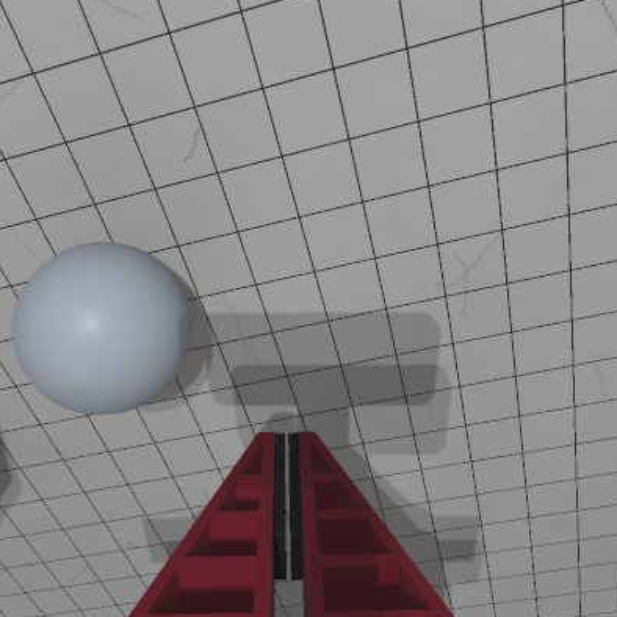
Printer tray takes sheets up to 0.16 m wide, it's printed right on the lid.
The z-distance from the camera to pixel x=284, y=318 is 0.173 m.
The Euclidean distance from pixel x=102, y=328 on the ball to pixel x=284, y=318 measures 0.059 m.
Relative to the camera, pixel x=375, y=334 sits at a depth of 0.176 m.
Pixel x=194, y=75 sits 0.136 m from the camera.
